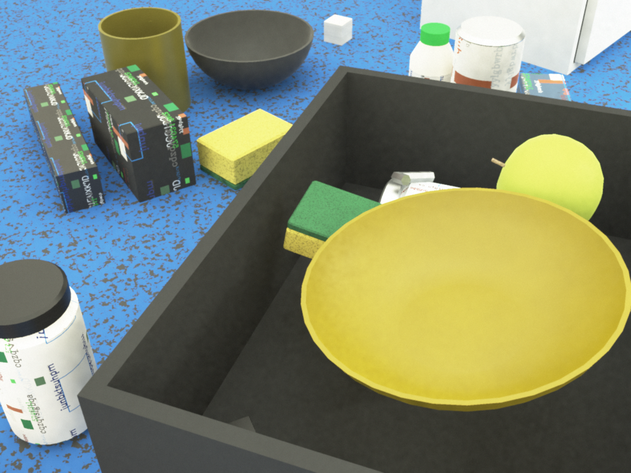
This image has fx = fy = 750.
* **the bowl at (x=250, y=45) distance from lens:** 95 cm
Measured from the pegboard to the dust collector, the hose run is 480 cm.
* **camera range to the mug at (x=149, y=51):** 78 cm
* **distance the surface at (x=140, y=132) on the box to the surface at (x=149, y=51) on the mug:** 15 cm
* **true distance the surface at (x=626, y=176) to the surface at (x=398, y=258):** 24 cm
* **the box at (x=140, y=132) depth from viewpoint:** 67 cm
